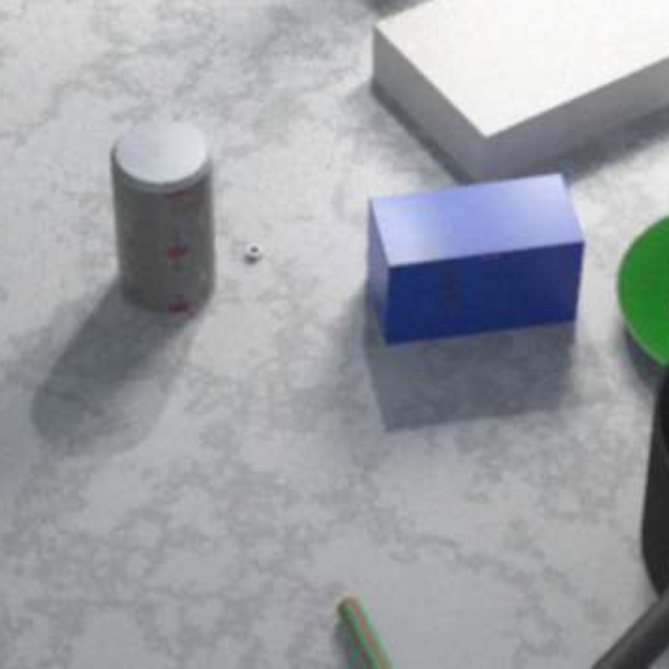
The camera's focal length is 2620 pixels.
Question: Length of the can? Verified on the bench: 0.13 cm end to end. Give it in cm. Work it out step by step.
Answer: 0.13 cm can't be right, so I'll go by the picture.
Depth ≈ 170.3 cm
Edge pixels: (160, 120), (167, 313)
Span in the image = √((167 - 160)² + (313 - 120)²) = 193 px
True span = depth × span in the image / focal length = 170.3 × 193 / 2620 = 12.5 cm
